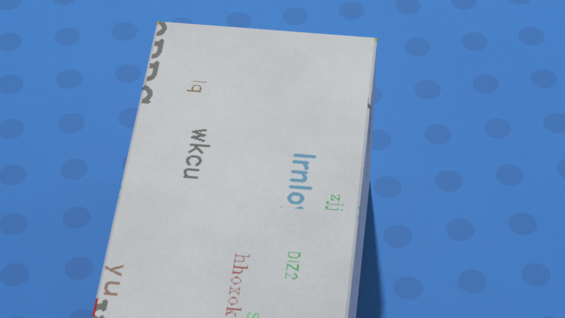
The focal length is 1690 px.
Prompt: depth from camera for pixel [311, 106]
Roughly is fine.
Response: 50 cm

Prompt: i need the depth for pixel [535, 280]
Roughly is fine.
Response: 55 cm

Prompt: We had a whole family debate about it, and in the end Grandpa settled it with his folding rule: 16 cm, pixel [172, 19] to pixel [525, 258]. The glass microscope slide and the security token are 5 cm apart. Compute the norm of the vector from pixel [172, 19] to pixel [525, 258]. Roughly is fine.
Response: 16 cm

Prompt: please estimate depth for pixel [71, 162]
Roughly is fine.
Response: 57 cm

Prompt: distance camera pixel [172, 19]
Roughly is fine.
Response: 61 cm

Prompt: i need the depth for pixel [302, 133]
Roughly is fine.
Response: 49 cm

